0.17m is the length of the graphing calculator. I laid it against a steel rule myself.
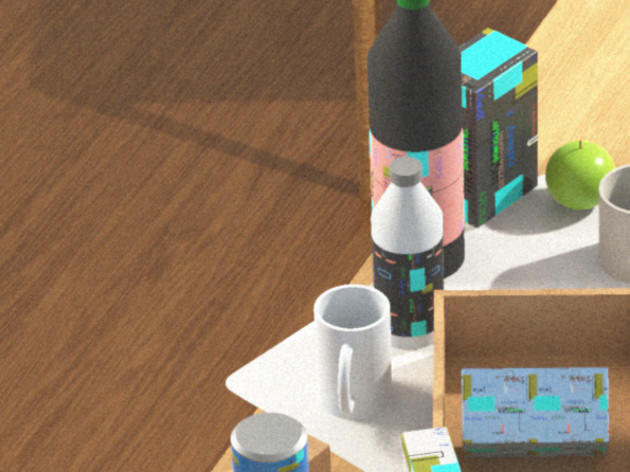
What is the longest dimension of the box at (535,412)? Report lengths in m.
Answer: 0.13
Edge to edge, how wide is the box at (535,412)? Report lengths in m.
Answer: 0.08
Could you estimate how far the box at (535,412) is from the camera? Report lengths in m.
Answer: 3.69
